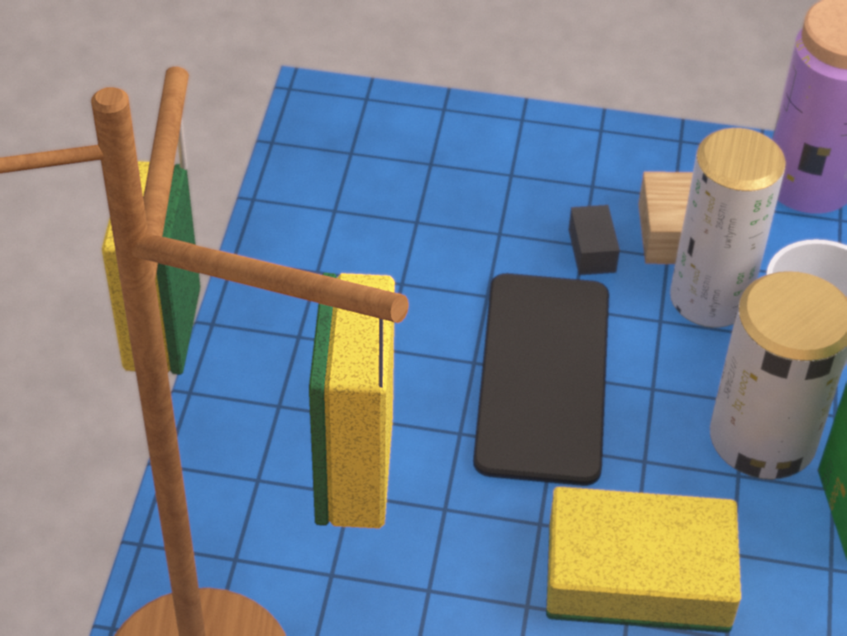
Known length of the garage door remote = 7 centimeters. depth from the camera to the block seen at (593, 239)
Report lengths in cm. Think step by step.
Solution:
Real size: about 4.7 cm
Edge pixels: (586, 206), (601, 273)
Apparent size = sqrt((601 - 586)^2 + (273 - 206)^2) = 69 px
Focal length: about 1770 px
Distance = focal length * real size / apparent size = 1770 * 4.7 / 69 = 120.6 cm
